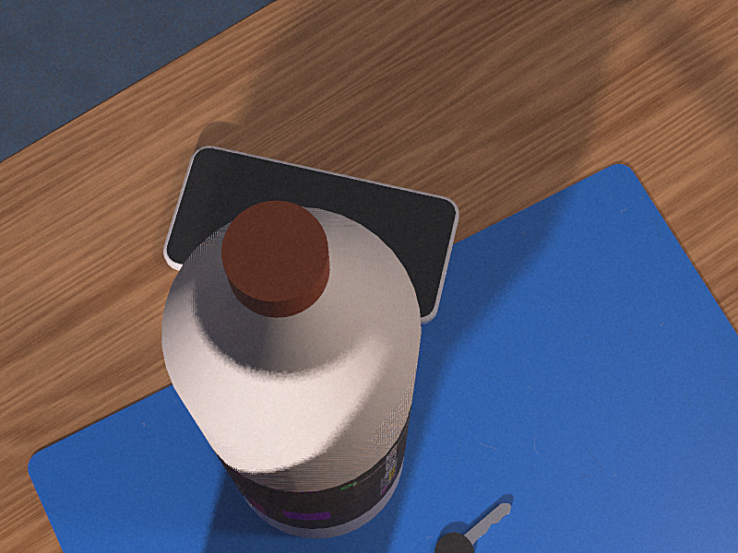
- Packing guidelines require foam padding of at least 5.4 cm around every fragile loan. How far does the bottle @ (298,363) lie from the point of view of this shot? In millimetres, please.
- ~386 mm
